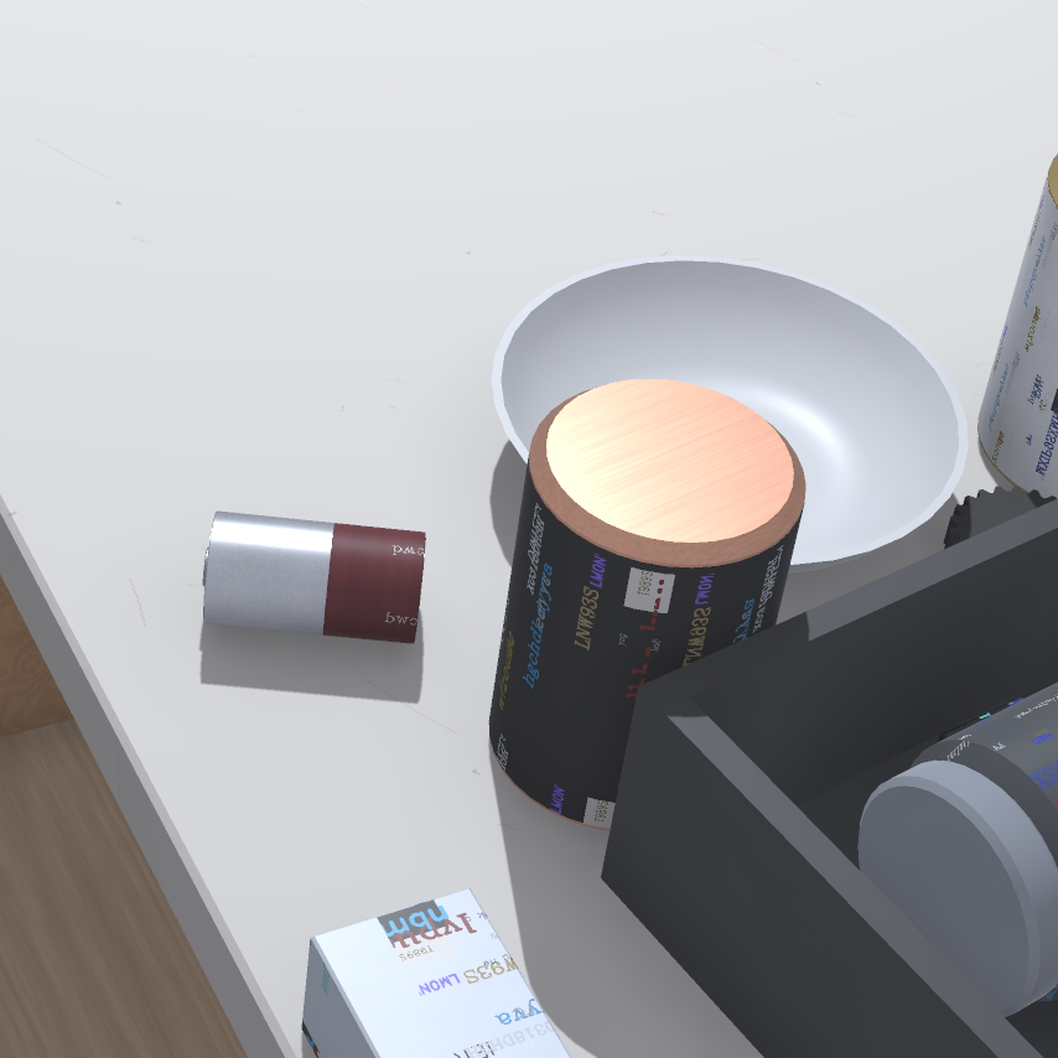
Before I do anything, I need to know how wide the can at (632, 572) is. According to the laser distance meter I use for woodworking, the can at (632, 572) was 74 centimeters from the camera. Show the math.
Depth = 74.0 cm (your figure)
Edge pixels: (511, 574), (756, 633)
Size in pixels = √((756 - 511)² + (633 - 574)²) = 252 px
Focal length ≈ 2790 px
True size = depth × size in pixels / focal length = 74.0 × 252 / 2790 = 6.7 cm
